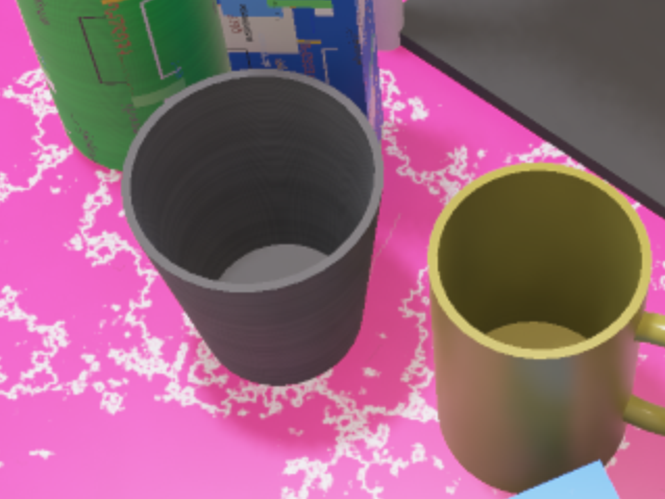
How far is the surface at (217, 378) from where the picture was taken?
65.4 centimetres

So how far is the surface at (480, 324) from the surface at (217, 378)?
9.8 centimetres

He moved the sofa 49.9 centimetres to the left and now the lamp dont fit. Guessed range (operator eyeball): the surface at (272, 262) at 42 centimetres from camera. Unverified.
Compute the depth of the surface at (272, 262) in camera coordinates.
67.1 centimetres

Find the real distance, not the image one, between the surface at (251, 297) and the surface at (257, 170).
8.7 centimetres

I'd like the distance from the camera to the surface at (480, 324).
64 centimetres

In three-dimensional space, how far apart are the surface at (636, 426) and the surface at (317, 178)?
14.4 centimetres

